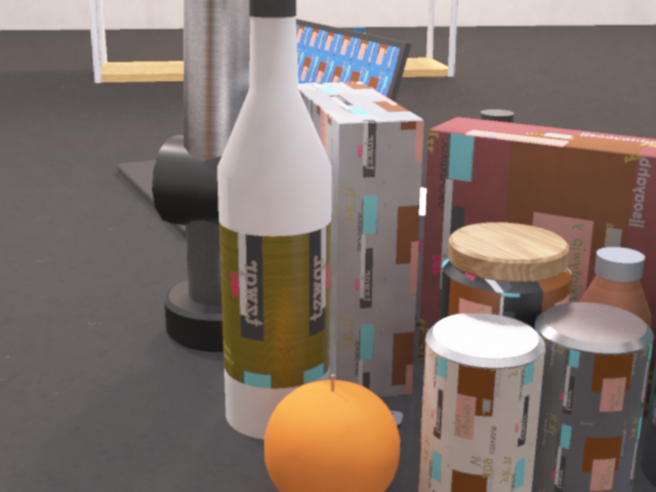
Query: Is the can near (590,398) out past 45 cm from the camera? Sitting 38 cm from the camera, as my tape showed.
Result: No
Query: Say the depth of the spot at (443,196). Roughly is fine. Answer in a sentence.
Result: The camera is 52 cm from the spot at (443,196).
